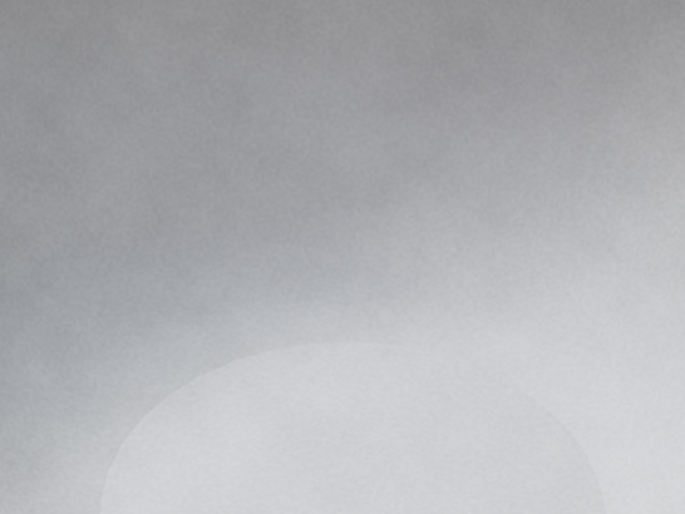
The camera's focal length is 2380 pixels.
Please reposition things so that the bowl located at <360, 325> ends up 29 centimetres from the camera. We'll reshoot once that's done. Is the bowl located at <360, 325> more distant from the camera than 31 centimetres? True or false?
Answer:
true
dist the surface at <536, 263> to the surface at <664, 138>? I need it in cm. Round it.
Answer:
3 centimetres
